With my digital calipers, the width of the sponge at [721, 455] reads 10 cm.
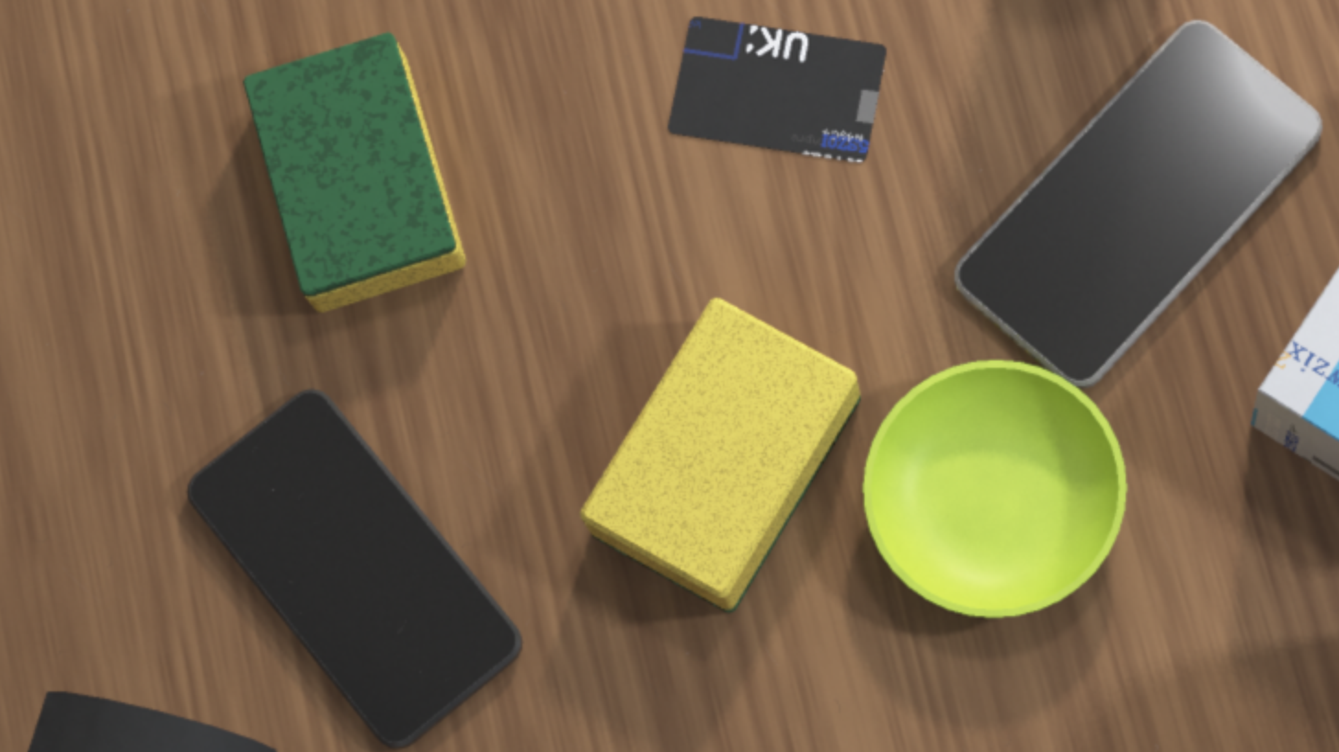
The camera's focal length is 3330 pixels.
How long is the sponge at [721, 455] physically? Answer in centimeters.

about 15 cm

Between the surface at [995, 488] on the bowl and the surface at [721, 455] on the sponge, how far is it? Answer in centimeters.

about 16 cm

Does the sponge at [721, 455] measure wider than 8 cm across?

yep

